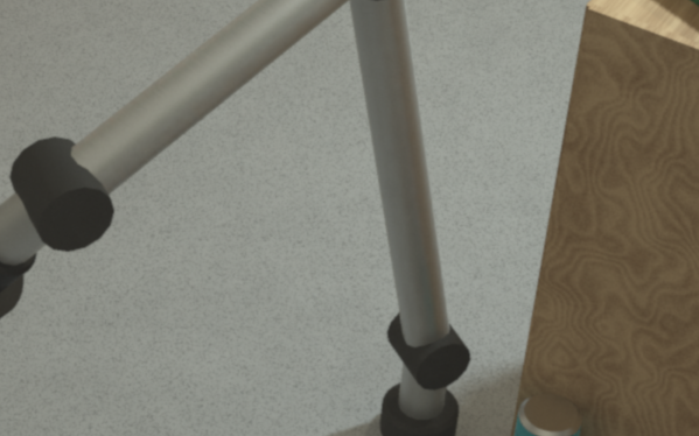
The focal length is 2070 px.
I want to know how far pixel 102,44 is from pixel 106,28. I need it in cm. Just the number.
3
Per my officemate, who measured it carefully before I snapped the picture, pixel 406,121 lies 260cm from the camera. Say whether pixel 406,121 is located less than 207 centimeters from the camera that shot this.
No.
